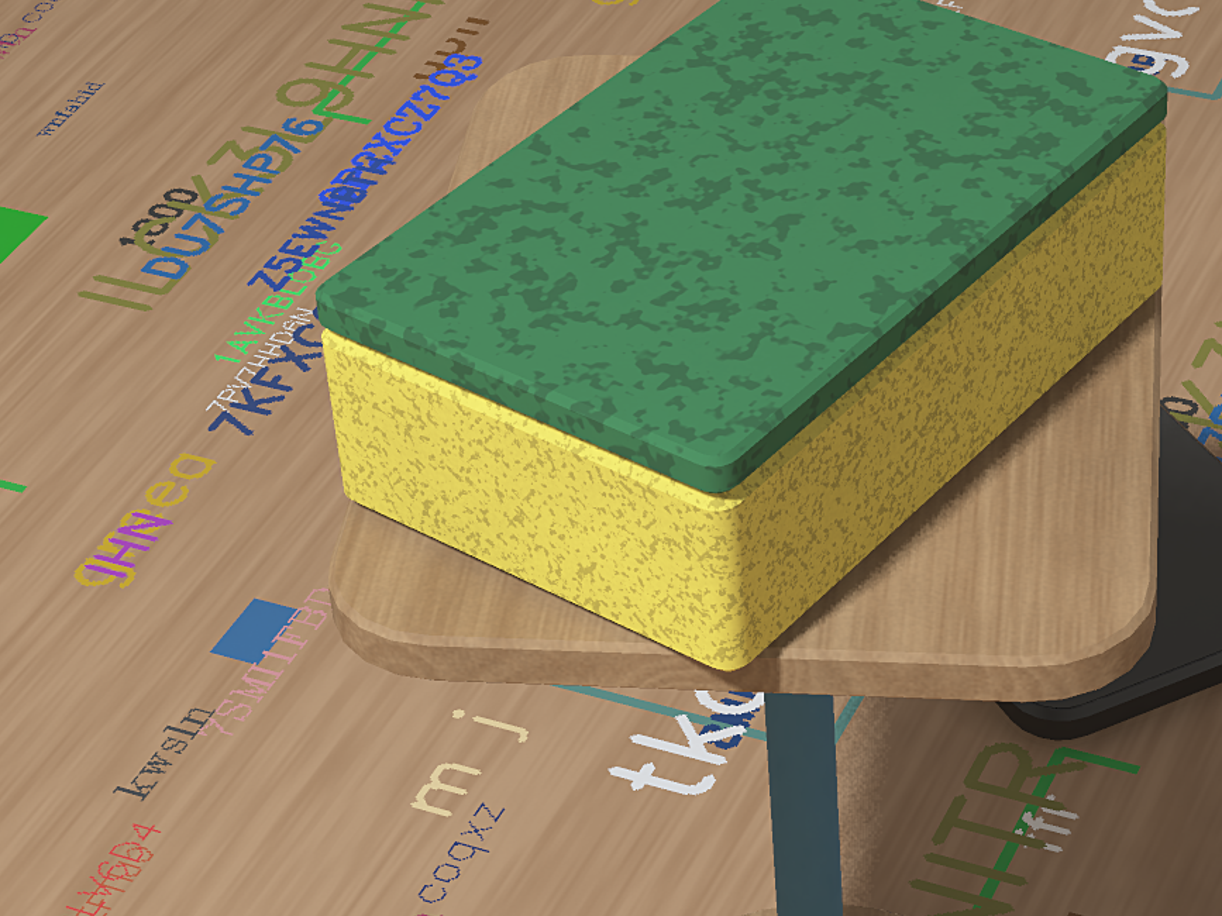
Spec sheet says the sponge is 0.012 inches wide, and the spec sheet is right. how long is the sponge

~4.5 inches

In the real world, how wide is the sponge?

0.012 inches can't be right. It looks like about 3.1 inches.

